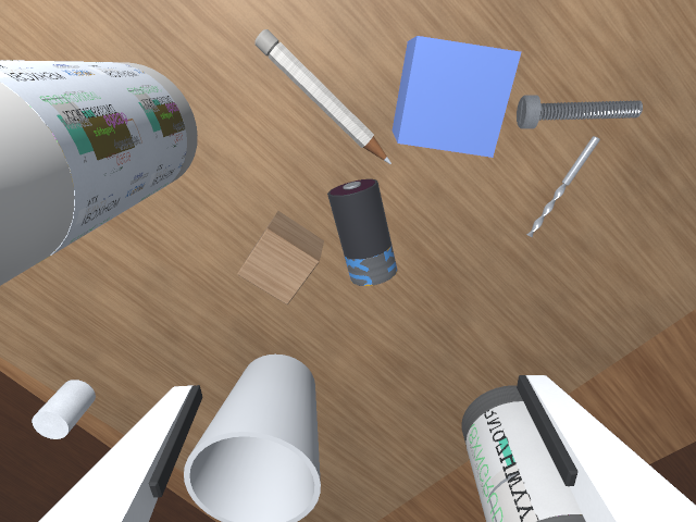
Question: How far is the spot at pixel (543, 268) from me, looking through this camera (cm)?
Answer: About 25 centimetres from the camera.

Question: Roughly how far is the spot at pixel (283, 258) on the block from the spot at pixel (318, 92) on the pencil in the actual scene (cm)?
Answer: 8.1 centimetres or so.

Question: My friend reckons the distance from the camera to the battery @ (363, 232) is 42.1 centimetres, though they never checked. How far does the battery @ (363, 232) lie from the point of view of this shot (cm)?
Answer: Estimated at 21.7 centimetres.

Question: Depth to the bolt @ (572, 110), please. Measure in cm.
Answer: The depth is 20.6 centimetres.

